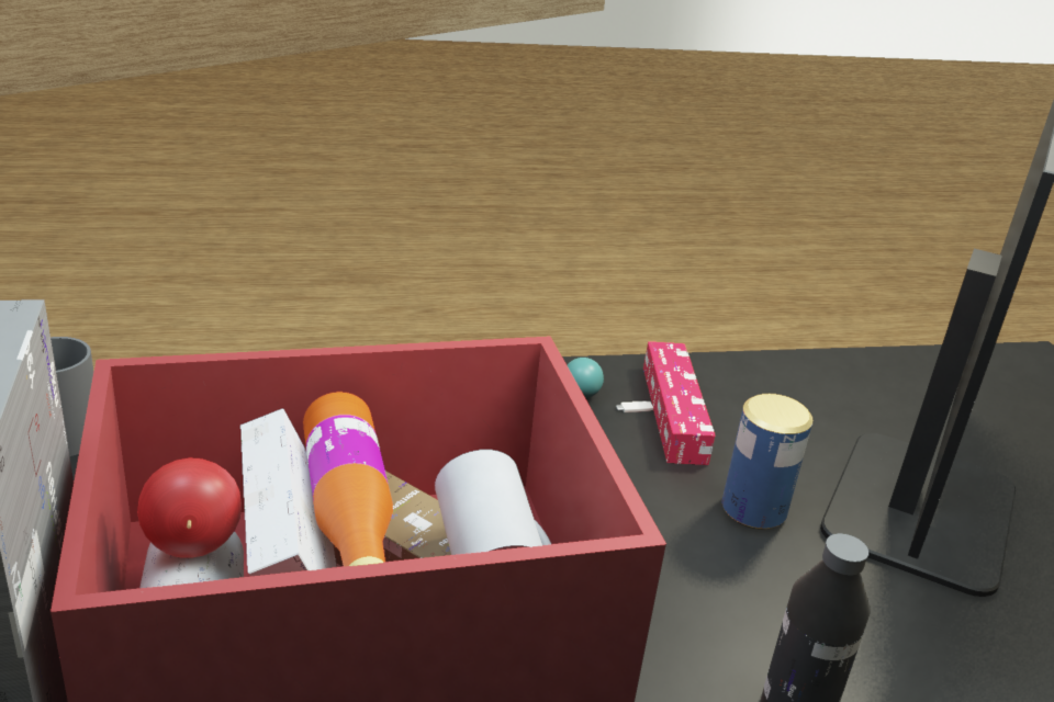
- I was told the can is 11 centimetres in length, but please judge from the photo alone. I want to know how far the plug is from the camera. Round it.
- 119 centimetres
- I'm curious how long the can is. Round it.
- 13 centimetres
